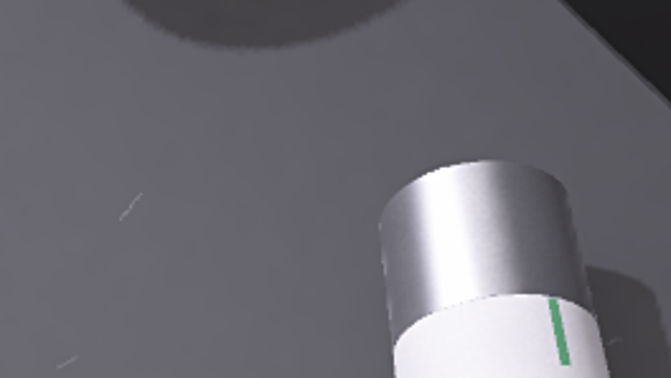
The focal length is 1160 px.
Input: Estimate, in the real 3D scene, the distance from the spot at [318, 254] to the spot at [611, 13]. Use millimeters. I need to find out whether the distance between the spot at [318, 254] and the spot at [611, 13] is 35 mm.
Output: My estimate is 806 mm.
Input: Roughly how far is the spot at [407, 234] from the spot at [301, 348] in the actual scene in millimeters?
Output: roughly 38 mm
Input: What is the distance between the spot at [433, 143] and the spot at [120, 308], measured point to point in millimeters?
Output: 70 mm or so.
